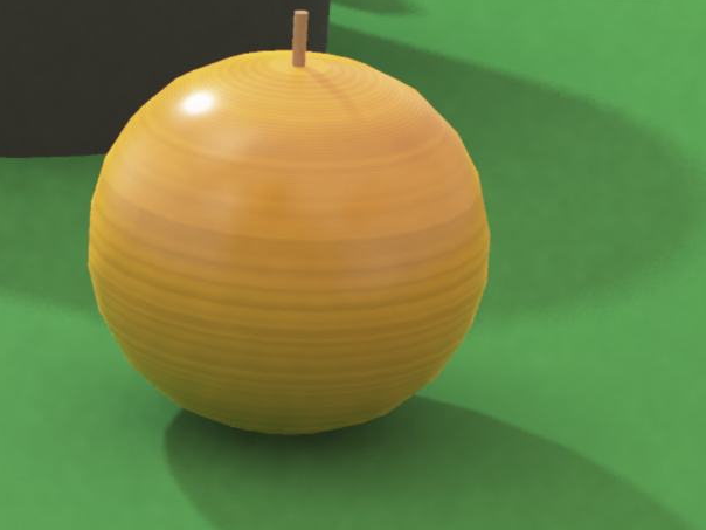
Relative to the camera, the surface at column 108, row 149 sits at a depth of 83.5 cm.
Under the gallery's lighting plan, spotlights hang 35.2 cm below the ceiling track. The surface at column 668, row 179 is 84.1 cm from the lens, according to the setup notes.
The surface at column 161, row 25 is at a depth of 83 cm.
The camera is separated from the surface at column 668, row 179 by 84.1 cm.
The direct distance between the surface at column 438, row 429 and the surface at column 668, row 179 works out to 16.4 cm.
